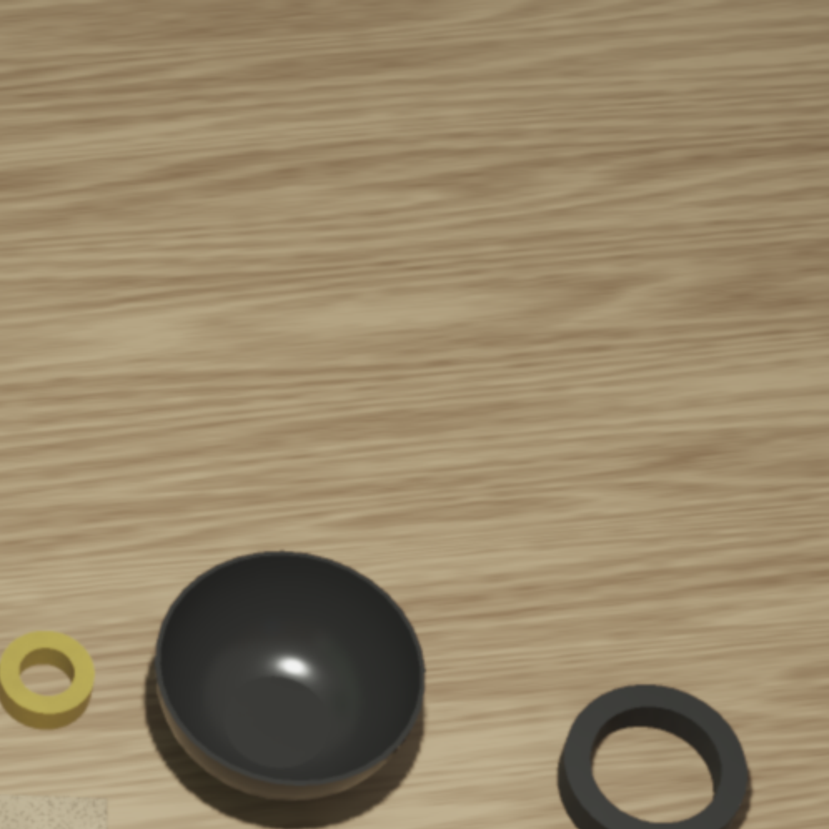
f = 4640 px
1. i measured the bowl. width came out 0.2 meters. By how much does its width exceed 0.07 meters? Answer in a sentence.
Going by the figure you gave, it's 0.13 meters.
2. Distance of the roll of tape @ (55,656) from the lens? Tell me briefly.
3.47 meters.
